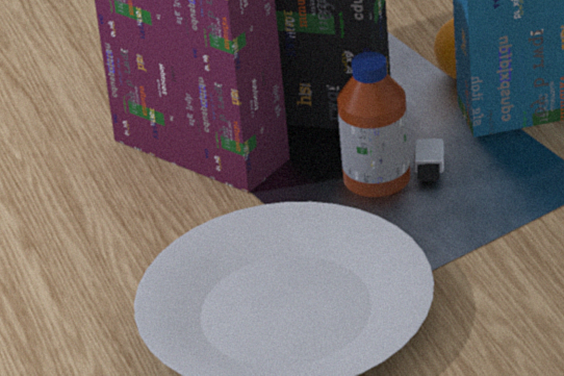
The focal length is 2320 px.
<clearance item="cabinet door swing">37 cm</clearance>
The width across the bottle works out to 6 cm.
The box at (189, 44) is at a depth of 201 cm.
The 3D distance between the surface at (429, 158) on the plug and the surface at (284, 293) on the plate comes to 21 cm.
